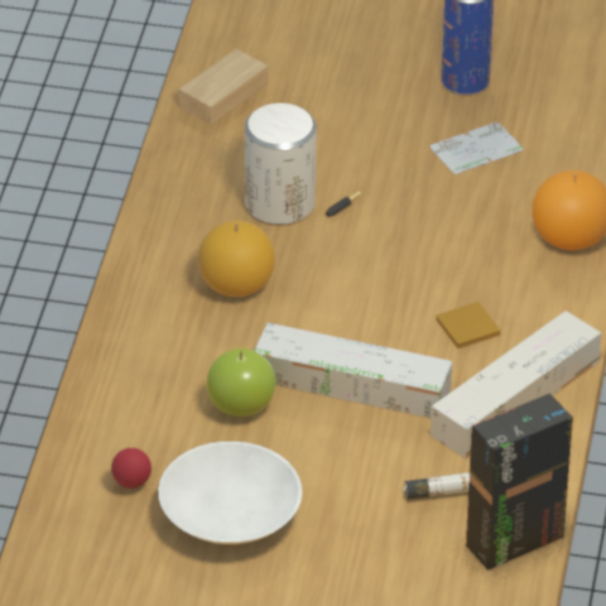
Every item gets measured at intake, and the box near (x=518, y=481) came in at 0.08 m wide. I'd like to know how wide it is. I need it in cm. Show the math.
True size = 8.0 cm (given)
No estimate is needed, so the answer is 8.0 cm.
